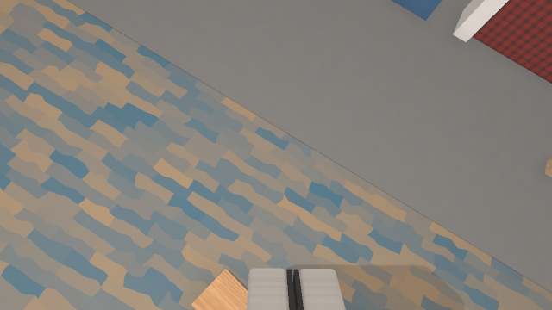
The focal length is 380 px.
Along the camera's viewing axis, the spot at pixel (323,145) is 58 inches out.
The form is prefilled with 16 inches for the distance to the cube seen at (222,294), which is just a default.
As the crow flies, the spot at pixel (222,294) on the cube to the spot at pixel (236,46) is 52 inches.
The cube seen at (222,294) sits 15 inches from the camera.
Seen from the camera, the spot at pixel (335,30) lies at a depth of 67 inches.
